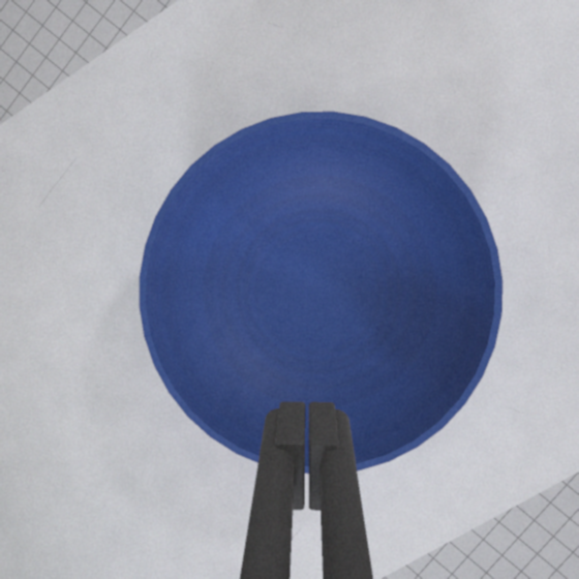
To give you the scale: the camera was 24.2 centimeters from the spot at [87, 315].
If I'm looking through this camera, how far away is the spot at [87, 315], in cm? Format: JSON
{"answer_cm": 24.2}
